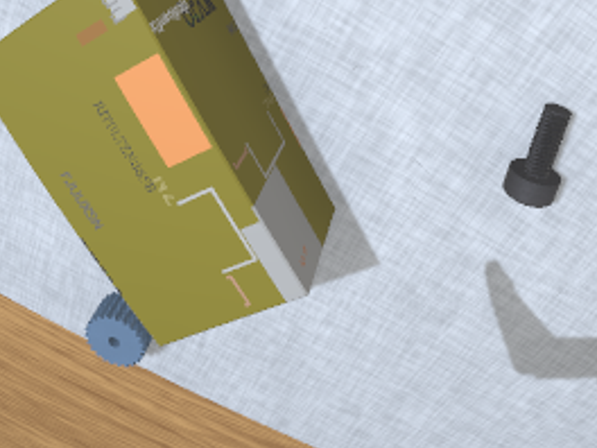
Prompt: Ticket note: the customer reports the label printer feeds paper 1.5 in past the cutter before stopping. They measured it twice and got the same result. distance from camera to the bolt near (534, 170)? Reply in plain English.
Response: It's 10.9 in away.

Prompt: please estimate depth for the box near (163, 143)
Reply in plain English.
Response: Roughly 9.7 in from the viewpoint.

